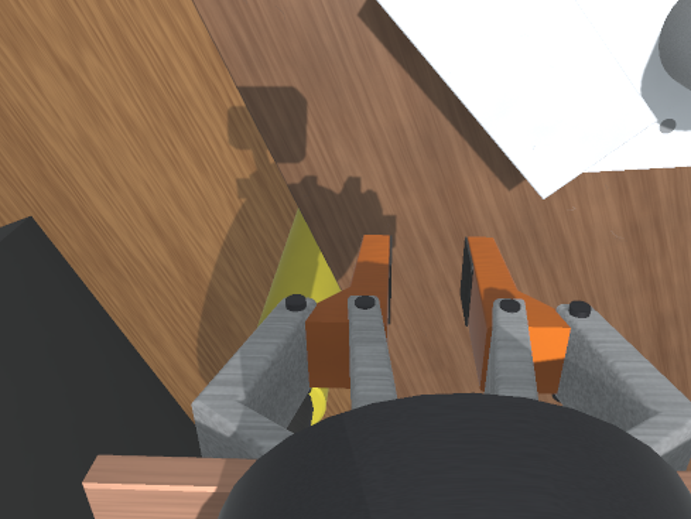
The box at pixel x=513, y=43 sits 31cm from the camera.
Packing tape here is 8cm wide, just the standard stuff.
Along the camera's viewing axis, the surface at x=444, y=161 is 43cm out.
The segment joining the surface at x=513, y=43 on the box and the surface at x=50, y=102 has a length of 106cm.
